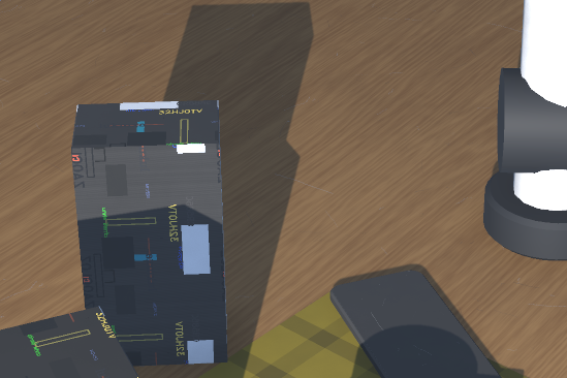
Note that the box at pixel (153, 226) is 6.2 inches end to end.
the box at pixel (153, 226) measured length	6.2 inches
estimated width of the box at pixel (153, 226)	3.2 inches
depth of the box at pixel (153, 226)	36.6 inches
